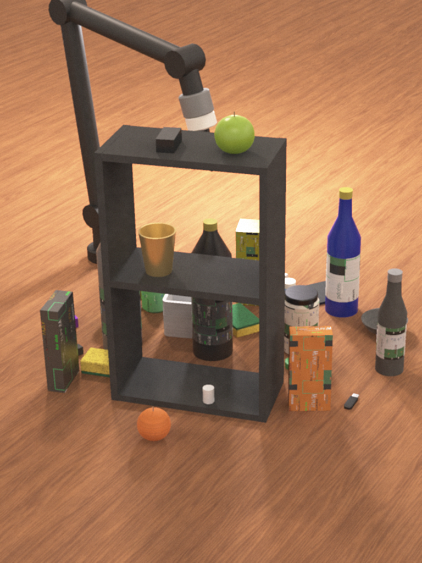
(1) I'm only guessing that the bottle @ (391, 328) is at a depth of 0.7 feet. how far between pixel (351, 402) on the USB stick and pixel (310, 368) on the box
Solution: approximately 0.4 feet
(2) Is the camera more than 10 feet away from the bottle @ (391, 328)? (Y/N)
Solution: N
